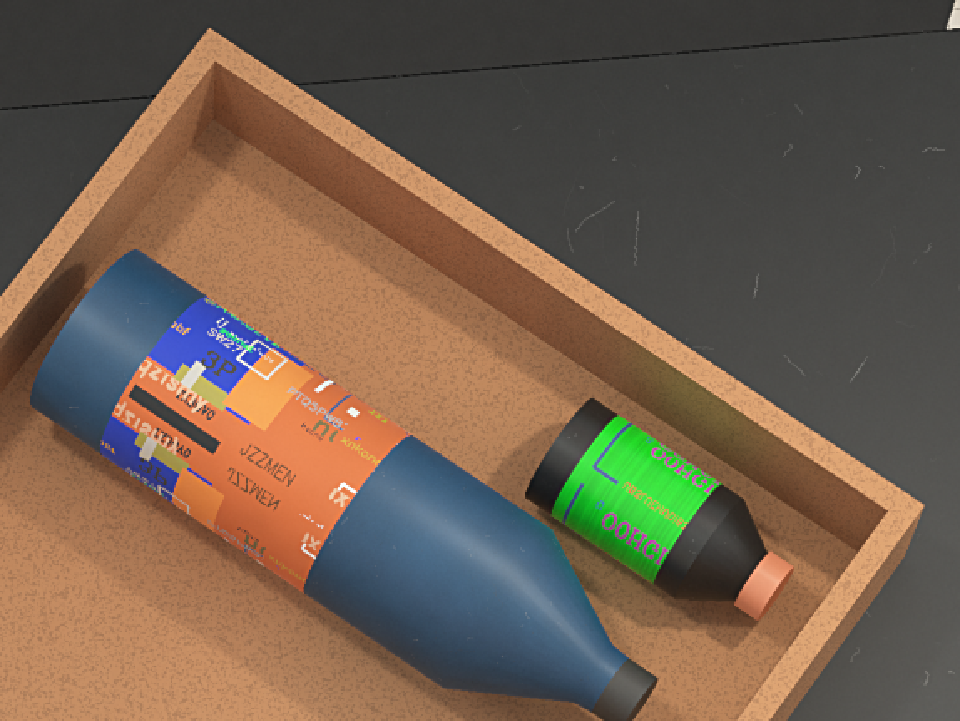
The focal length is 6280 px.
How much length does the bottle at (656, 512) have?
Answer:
around 0.12 m
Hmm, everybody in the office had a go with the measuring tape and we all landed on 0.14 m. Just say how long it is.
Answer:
0.14 m
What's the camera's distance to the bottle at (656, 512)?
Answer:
around 3.25 m
